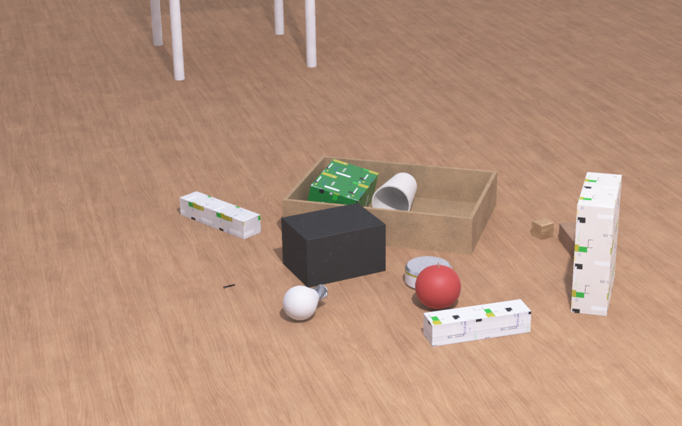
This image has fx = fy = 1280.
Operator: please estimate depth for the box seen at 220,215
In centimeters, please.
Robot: 257
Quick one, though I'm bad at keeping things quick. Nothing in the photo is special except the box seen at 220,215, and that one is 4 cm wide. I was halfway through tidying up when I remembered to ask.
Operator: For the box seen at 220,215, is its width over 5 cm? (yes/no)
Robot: No
